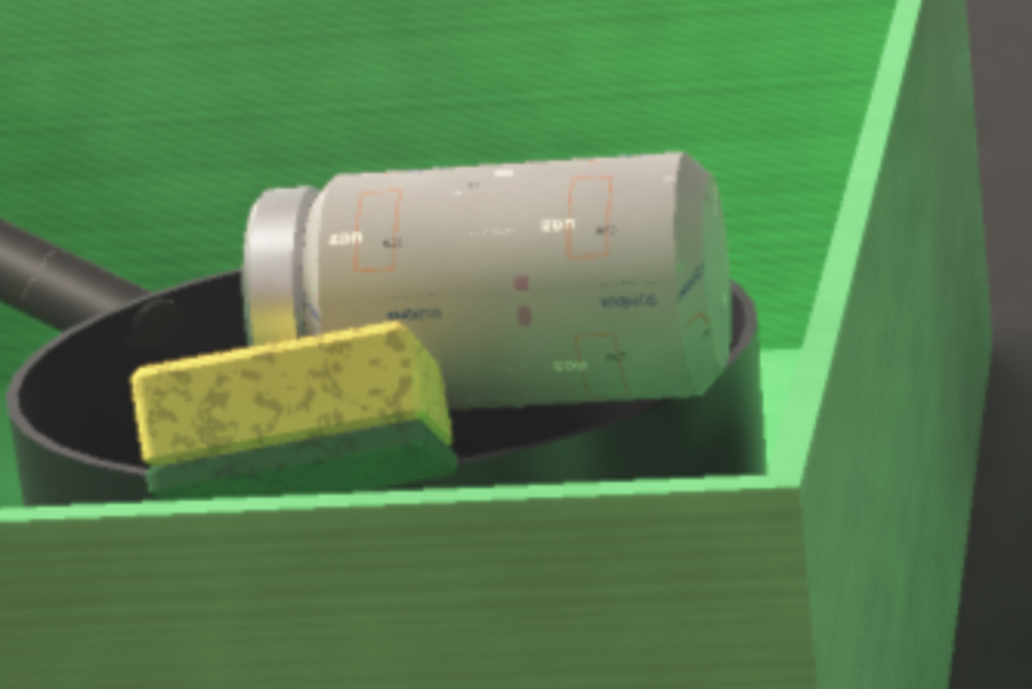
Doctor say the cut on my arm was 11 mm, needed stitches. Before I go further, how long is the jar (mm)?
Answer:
approximately 120 mm
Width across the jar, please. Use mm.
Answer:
approximately 59 mm
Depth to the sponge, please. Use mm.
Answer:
approximately 855 mm
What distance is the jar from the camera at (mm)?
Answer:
approximately 956 mm
